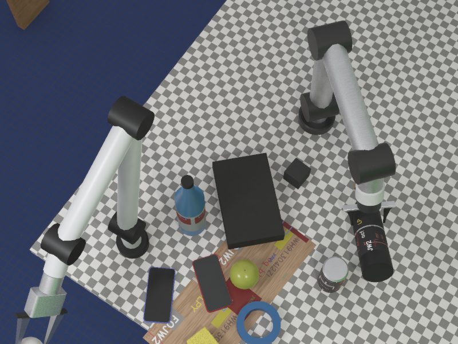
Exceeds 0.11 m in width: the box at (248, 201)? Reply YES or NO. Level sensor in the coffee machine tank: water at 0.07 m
YES
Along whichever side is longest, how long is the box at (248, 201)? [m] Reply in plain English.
It's 0.25 m long.
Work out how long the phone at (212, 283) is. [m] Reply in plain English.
My estimate is 0.14 m.
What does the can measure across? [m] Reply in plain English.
Looks like 0.06 m.
